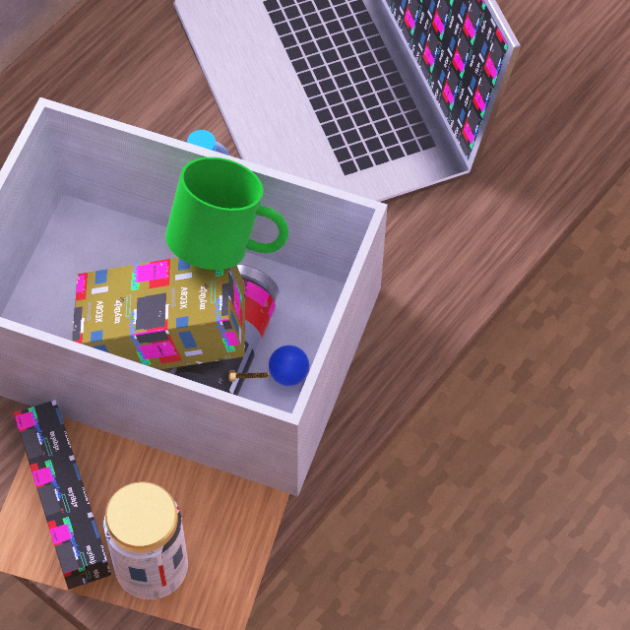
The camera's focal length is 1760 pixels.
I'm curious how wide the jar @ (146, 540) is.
7 centimetres
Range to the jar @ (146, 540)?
162 centimetres
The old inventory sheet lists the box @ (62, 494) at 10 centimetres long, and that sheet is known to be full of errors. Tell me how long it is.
19 centimetres
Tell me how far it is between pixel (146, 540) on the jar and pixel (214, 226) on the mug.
31 centimetres
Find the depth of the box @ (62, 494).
175 centimetres
